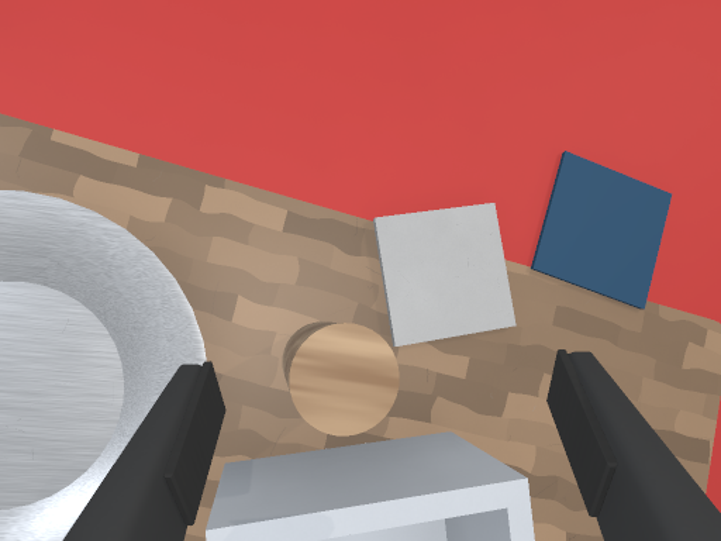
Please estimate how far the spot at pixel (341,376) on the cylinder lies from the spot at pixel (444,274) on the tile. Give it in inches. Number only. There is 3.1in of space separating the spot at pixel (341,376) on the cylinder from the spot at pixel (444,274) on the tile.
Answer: 3.1
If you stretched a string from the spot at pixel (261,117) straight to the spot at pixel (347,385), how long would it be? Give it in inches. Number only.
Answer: 4.4
